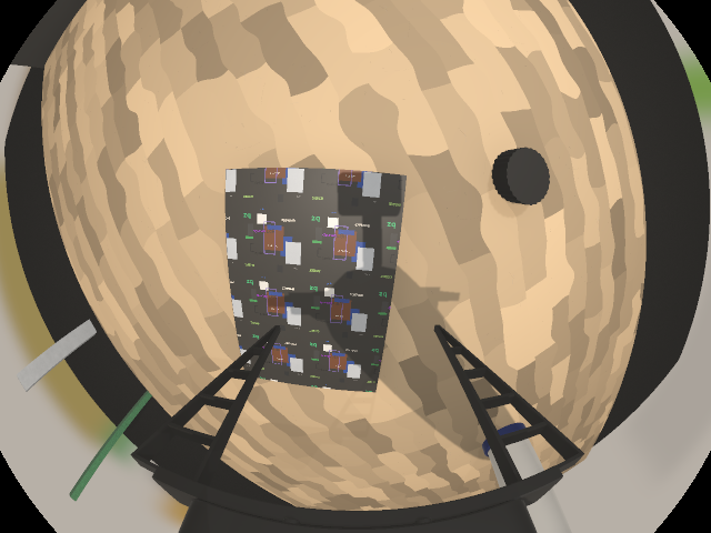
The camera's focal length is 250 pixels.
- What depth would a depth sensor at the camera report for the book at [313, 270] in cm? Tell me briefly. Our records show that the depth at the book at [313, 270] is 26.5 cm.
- No need to estimate: it's 26.5 cm.
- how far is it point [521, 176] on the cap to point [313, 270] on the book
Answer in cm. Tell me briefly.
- It comes to 24.8 cm.
